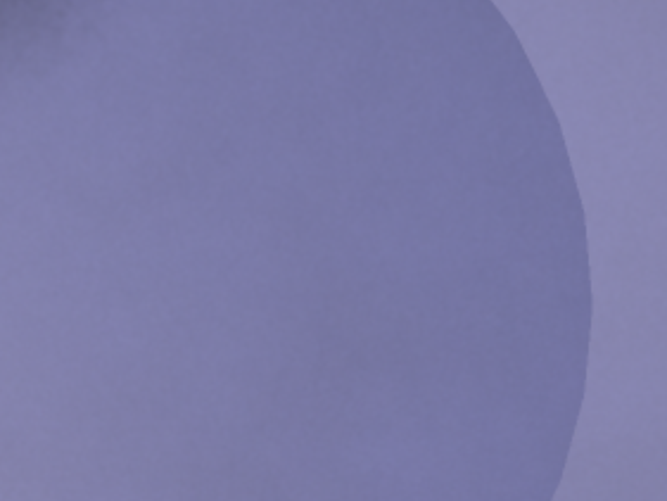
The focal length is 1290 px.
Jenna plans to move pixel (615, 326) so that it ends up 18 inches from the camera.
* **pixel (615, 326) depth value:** 6.3 inches
